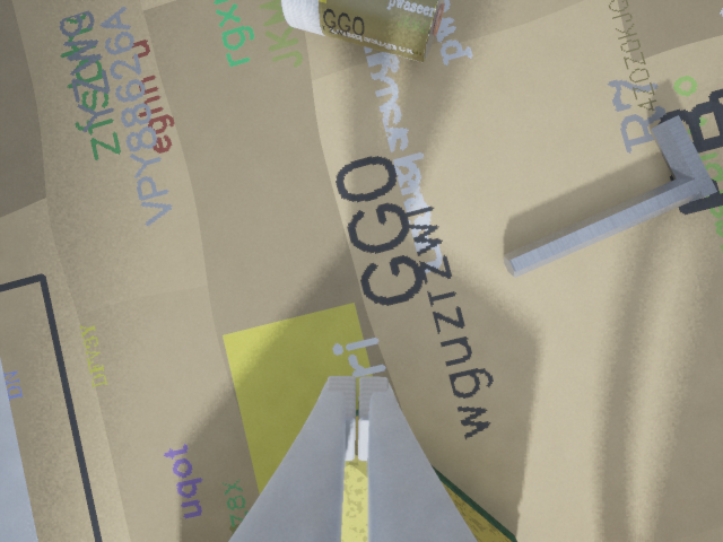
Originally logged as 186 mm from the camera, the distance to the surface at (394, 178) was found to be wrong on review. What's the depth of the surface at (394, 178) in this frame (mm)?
136
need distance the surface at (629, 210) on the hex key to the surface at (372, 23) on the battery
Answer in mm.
103
